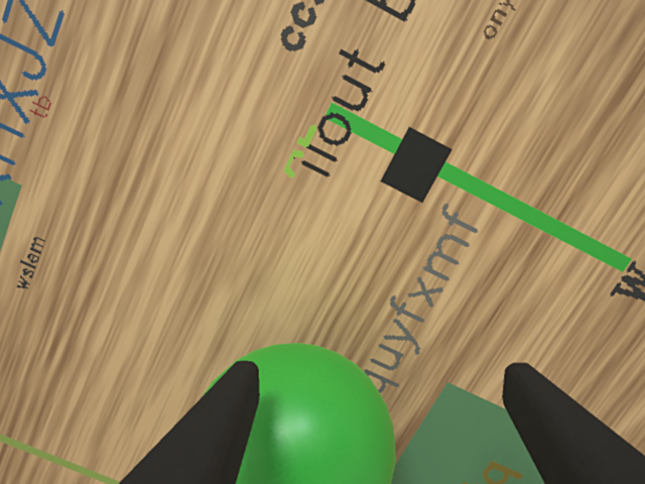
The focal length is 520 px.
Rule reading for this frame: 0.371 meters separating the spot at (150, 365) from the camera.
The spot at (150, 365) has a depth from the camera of 0.371 meters.
